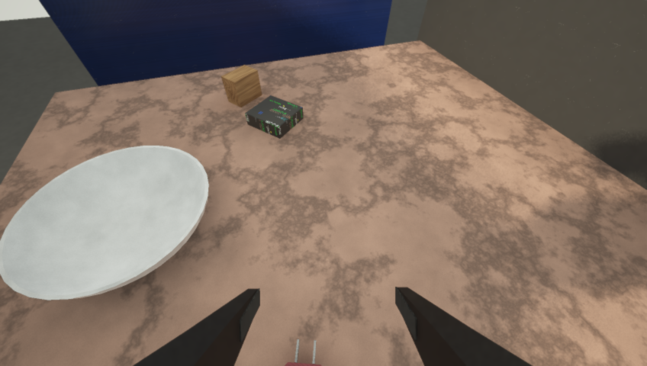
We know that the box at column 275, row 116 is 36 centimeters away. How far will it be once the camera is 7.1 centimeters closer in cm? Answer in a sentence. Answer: That comes to 28.9 centimeters.
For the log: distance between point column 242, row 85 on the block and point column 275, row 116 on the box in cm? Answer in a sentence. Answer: I get 8.4 centimeters.
